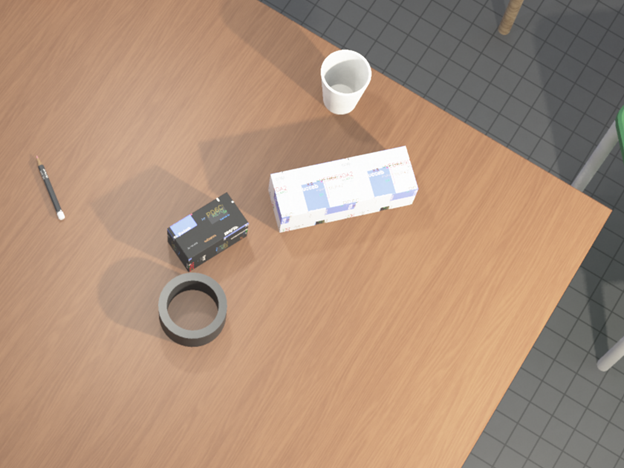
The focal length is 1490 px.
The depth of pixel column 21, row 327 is 219cm.
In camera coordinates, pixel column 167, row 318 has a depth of 217cm.
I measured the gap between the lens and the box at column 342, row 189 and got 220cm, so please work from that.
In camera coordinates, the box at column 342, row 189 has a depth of 220cm.
